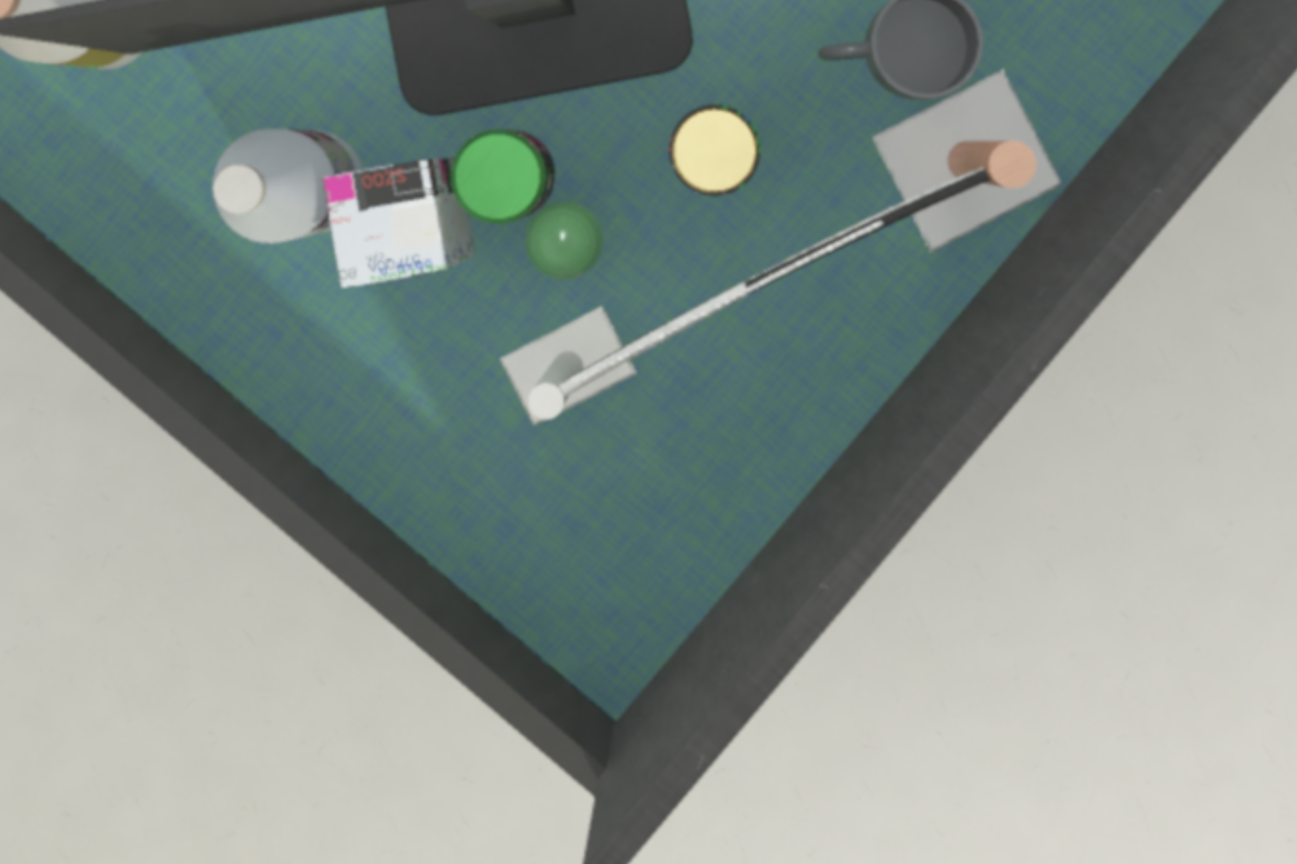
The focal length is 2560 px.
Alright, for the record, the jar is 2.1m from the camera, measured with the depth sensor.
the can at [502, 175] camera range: 2.1m.
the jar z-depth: 2.1m.
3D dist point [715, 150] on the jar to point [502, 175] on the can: 0.2m.
